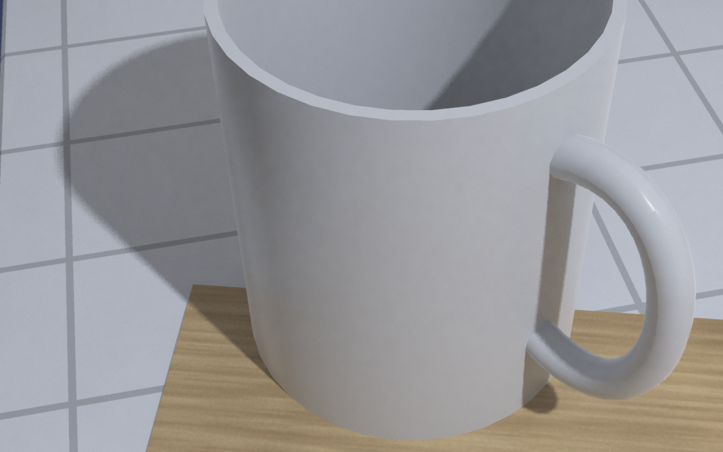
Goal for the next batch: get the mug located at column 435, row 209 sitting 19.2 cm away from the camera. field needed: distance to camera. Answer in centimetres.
23.1
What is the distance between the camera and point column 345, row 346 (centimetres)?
27
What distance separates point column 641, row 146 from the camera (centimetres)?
36.9
